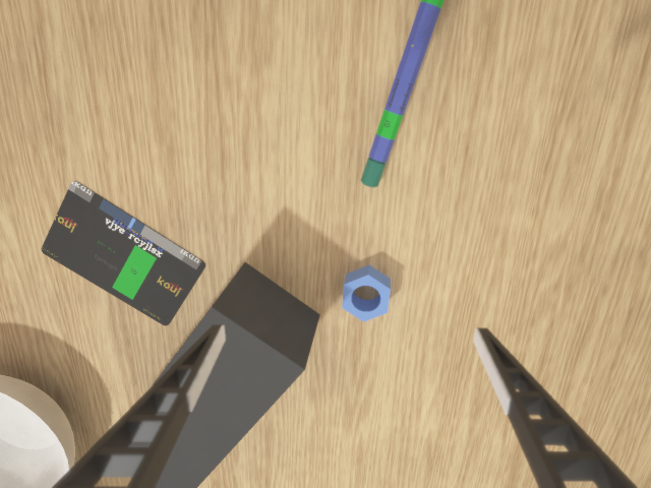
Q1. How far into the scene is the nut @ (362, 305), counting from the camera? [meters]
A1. 0.257 m

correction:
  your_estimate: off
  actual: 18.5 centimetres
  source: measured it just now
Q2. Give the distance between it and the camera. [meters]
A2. 0.185 m

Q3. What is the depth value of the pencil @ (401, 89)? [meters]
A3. 0.151 m

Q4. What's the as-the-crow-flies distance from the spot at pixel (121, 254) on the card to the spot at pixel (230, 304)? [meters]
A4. 0.064 m

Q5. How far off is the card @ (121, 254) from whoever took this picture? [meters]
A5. 0.196 m

